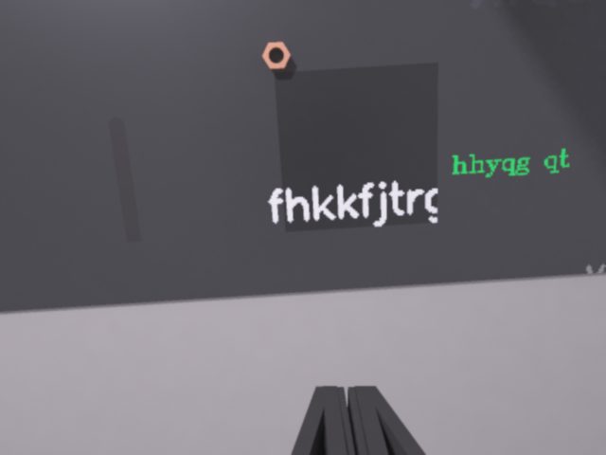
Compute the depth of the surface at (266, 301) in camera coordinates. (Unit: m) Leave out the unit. 0.22
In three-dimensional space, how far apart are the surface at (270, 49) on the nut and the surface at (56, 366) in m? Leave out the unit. 0.177
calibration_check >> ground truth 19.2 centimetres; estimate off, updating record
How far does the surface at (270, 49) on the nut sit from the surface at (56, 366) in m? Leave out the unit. 0.192
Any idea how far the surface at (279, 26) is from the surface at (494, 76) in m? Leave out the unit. 0.099
